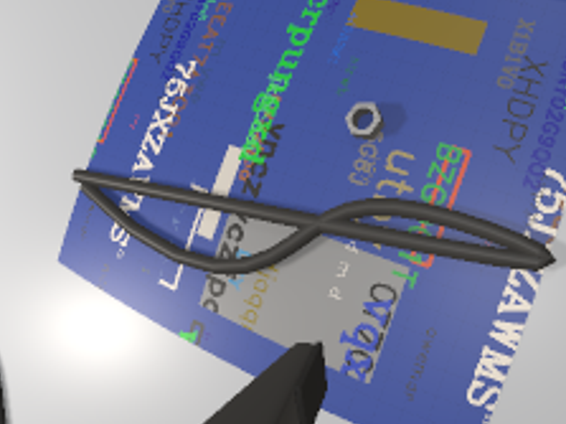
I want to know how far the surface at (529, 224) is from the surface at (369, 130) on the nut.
~7 centimetres.
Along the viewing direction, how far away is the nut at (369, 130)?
~20.4 centimetres.
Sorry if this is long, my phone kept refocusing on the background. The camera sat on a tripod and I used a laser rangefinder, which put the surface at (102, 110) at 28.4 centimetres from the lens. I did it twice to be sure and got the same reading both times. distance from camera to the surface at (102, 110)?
28.4 centimetres.
